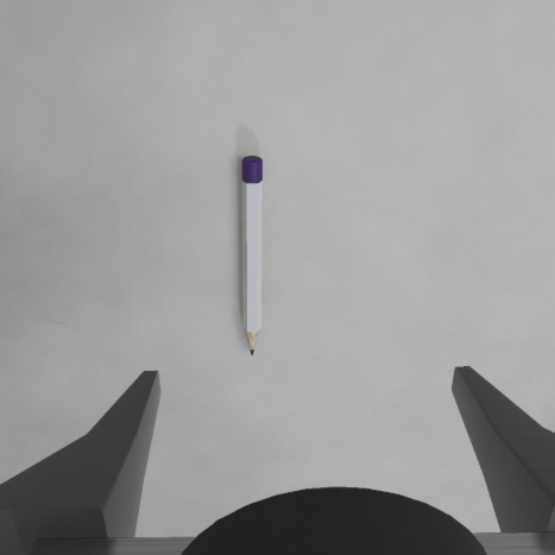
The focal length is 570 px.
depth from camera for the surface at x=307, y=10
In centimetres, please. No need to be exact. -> 25 centimeters
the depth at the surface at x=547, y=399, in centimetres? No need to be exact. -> 36 centimeters
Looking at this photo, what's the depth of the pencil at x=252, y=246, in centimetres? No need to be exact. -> 30 centimeters
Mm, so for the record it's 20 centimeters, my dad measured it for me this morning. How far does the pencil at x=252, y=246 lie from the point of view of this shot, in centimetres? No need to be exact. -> 20 centimeters
